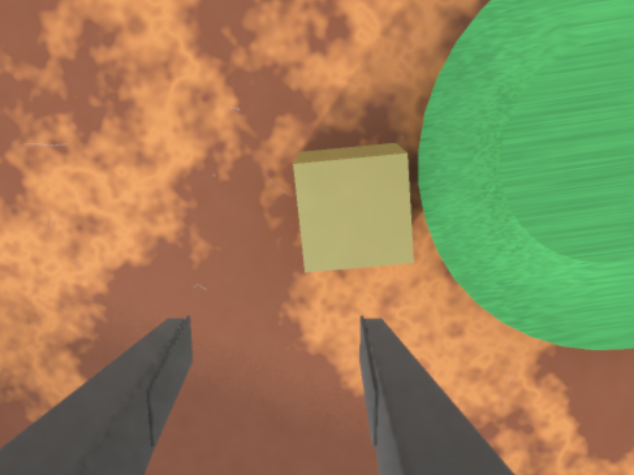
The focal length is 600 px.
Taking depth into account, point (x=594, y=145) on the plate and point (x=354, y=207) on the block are 0.108 metres apart.
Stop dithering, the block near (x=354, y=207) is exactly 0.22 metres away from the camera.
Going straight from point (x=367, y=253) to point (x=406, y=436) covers 0.138 metres.
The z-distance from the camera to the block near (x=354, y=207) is 0.22 metres.
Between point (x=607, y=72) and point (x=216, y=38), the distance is 0.158 metres.
